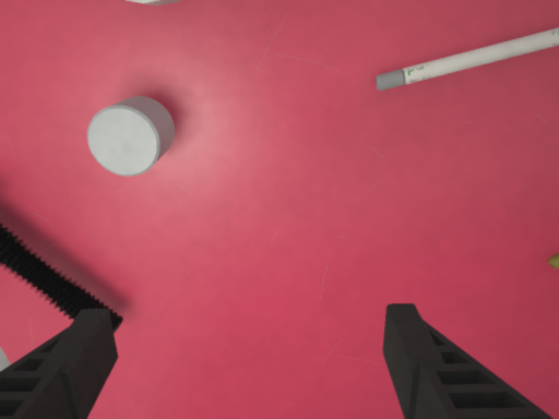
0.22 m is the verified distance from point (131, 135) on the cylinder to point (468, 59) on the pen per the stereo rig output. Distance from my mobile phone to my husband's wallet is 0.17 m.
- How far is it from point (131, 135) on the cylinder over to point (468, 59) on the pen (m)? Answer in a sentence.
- I get 0.22 m.
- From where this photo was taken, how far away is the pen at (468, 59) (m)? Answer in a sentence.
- The camera is 0.27 m from the pen at (468, 59).
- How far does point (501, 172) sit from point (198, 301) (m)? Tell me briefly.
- Straight line: 0.26 m.
